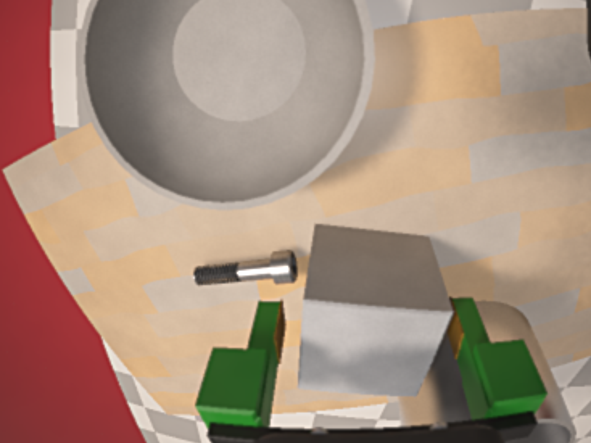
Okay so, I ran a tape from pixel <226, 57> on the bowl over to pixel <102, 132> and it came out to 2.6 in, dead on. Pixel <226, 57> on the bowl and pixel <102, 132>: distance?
2.6 in

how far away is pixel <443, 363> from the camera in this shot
7.7 in

